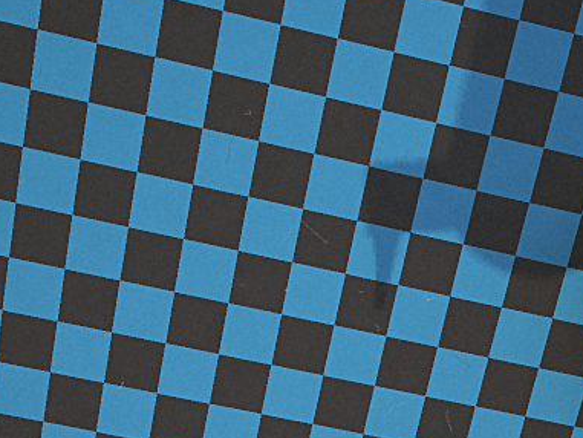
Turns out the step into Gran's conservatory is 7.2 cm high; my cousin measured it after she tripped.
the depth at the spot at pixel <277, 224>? 21.9 cm.
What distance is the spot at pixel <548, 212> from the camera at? 20.8 cm.
